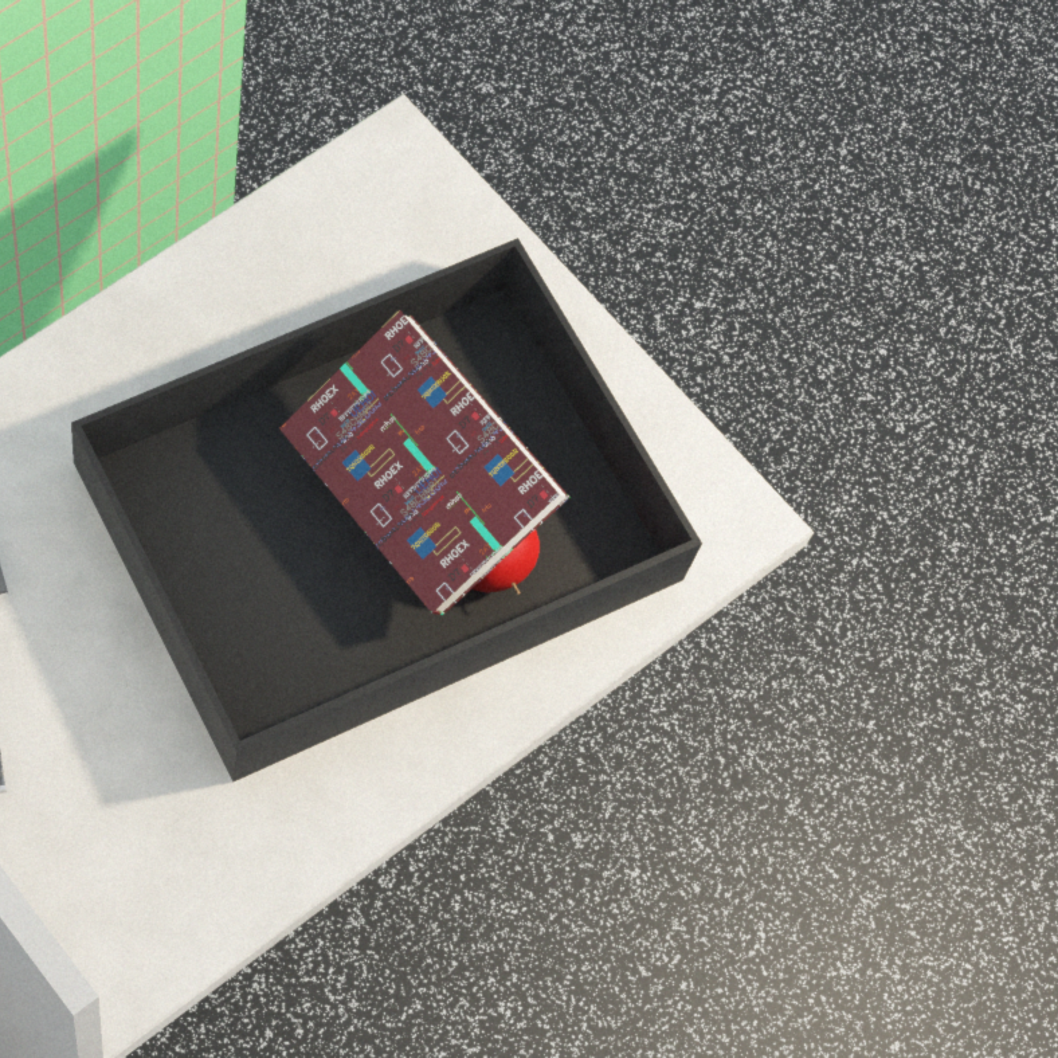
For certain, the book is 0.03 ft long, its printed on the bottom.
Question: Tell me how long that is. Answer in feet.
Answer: Roughly 0.7 ft. The 0.03 ft figure must have the wrong number or unit.

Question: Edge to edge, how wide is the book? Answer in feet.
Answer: 0.5 ft.

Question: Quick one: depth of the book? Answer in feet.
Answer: 6.3 ft.

